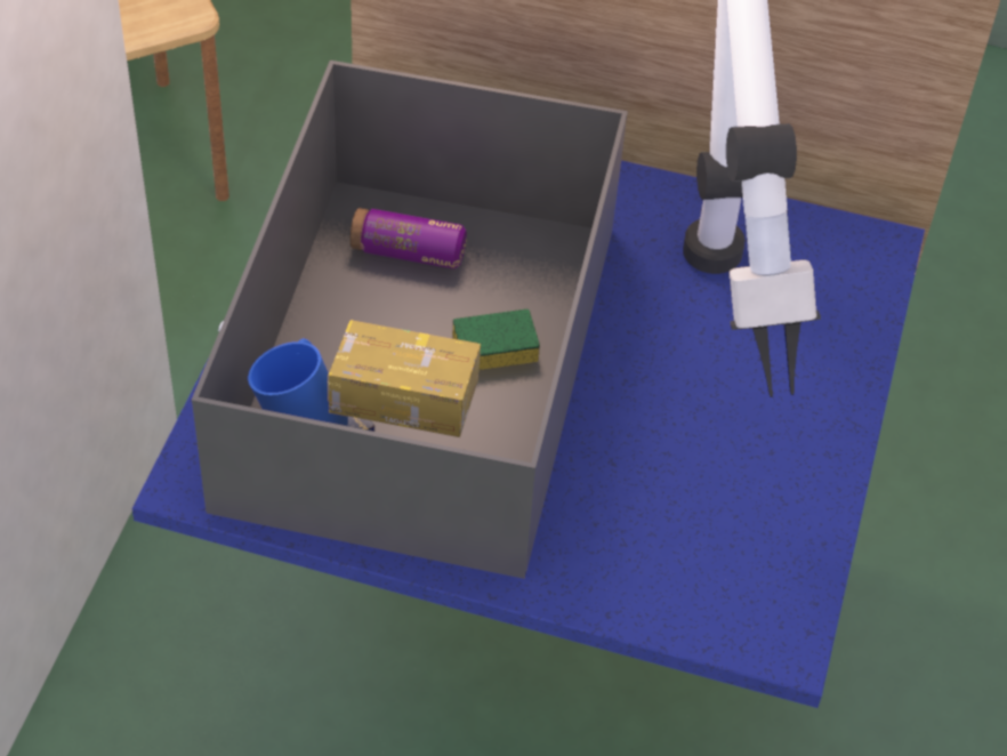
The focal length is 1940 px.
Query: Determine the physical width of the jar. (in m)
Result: 0.06 m
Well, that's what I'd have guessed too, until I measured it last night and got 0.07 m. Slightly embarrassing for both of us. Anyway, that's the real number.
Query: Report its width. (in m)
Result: 0.07 m
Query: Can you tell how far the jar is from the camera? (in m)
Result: 3.05 m
